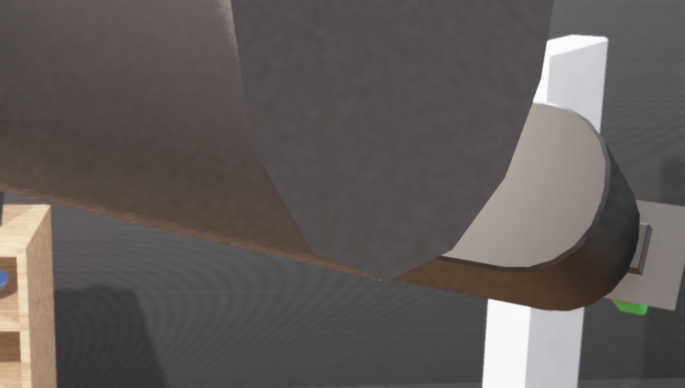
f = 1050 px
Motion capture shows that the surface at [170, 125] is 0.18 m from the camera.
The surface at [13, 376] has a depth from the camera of 2.555 m.
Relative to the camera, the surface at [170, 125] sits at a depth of 0.18 m.
